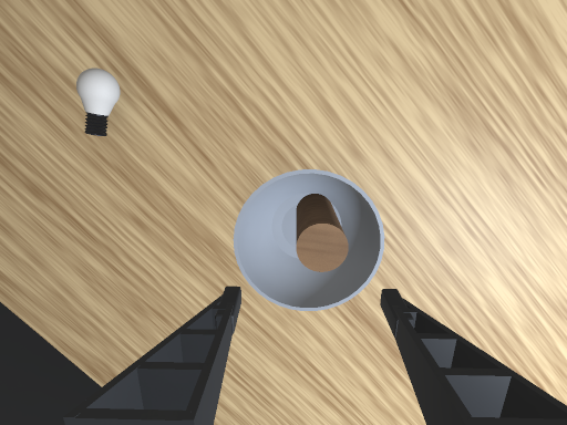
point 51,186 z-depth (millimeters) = 304
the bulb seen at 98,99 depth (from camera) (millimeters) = 256
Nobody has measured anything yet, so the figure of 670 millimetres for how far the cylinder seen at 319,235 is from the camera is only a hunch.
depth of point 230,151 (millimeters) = 290
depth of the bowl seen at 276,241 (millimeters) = 305
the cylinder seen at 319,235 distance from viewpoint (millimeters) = 206
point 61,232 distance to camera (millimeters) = 316
